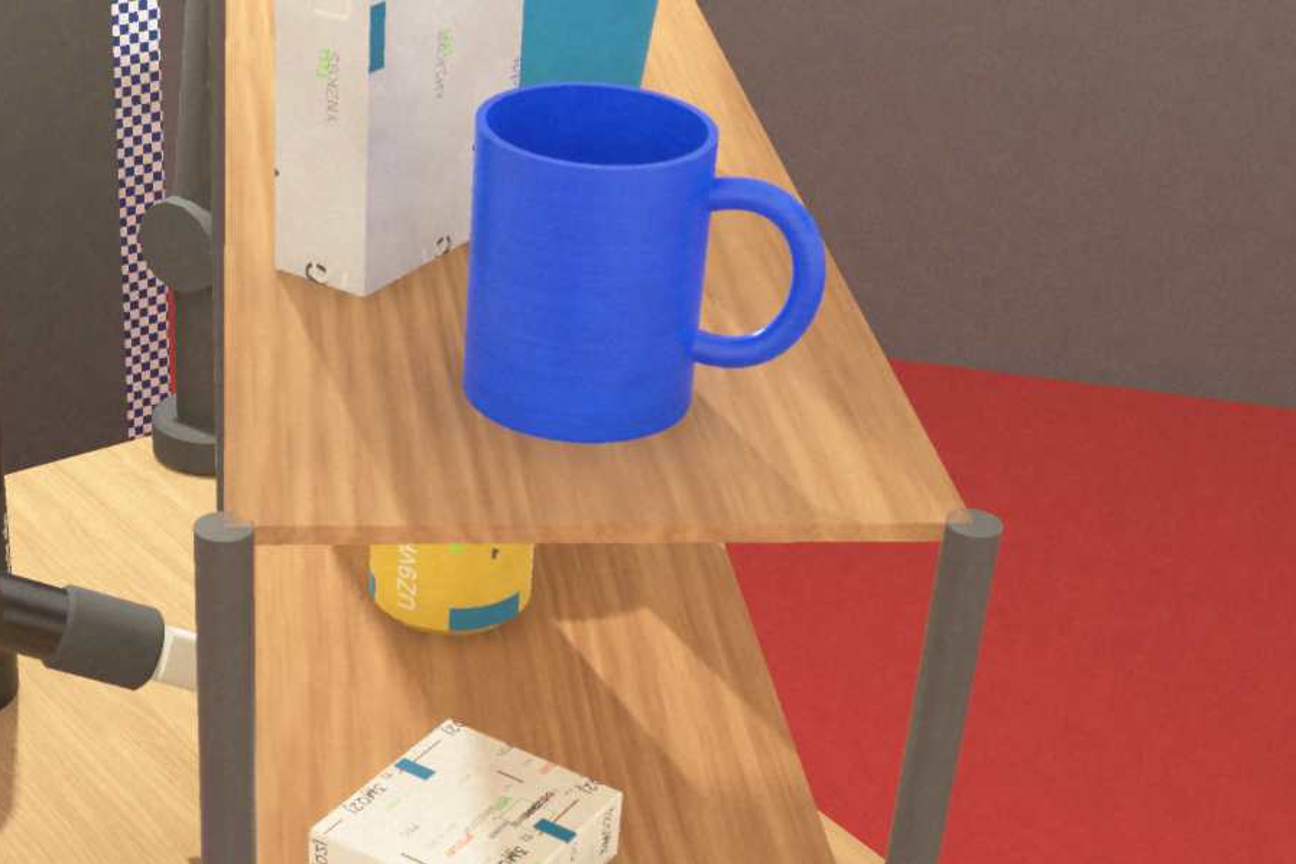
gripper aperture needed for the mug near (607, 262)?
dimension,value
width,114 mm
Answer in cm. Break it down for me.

Actual span ≈ 11.4 cm, as given
Answer: 11.4 cm
